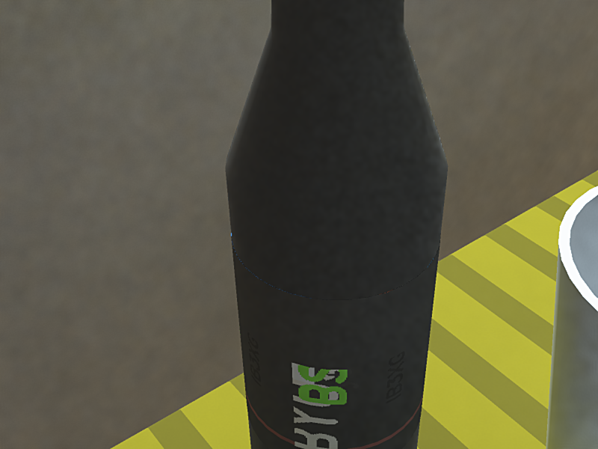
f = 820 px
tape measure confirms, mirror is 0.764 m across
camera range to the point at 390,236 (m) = 0.204
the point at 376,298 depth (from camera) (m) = 0.216
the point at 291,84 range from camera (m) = 0.192
